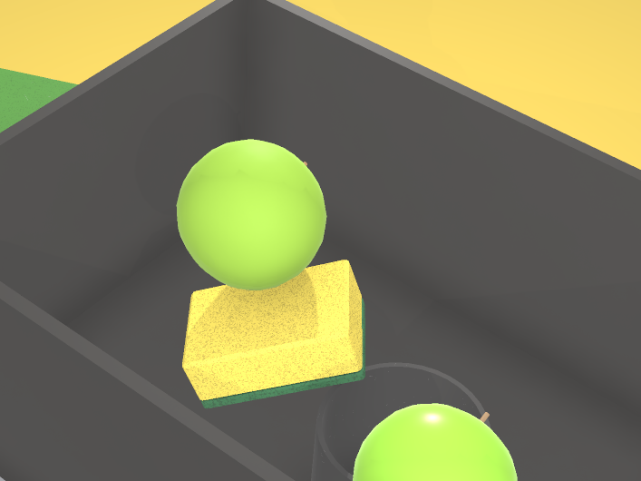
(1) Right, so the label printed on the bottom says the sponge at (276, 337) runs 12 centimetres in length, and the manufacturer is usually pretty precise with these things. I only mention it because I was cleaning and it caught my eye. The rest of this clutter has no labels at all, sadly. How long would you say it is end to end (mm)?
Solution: 120
